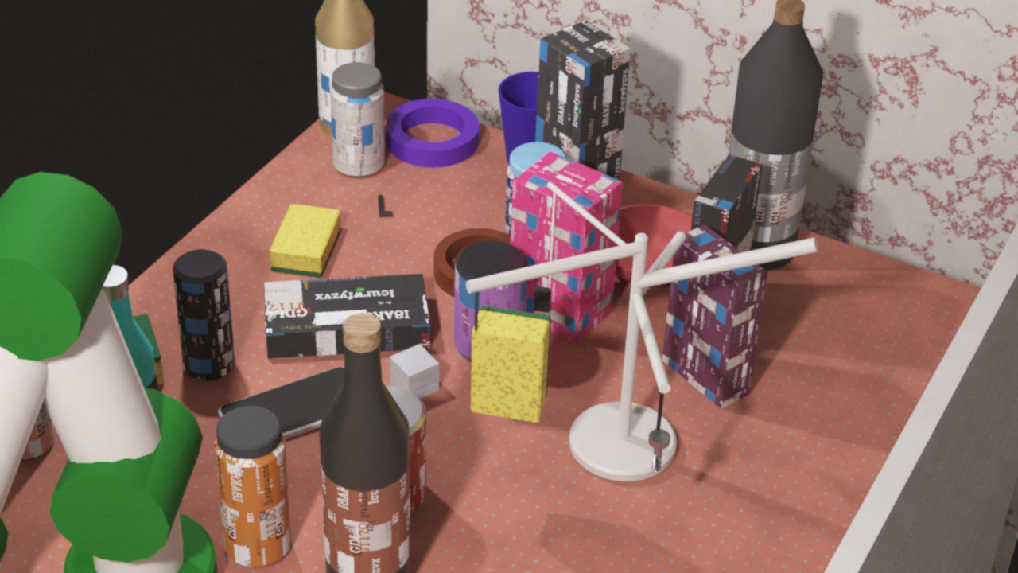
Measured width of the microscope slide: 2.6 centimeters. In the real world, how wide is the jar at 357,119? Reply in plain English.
roughly 6 centimeters
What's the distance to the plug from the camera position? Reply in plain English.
About 183 centimeters from the camera.
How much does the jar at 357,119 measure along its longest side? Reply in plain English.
That's around 13 centimeters.
